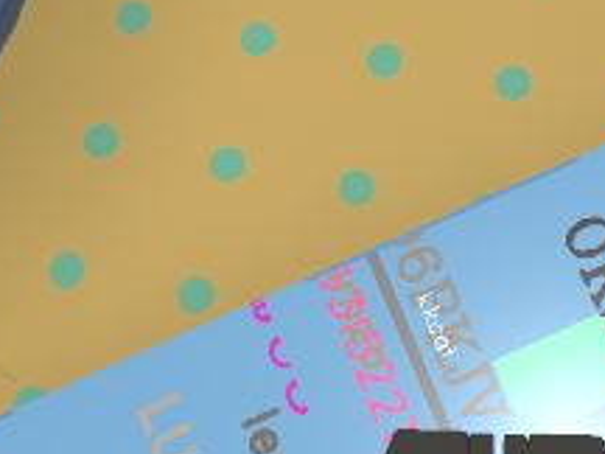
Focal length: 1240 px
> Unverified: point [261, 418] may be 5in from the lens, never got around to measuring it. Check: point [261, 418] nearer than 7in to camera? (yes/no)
No.
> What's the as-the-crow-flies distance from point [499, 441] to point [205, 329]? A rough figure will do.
2in.
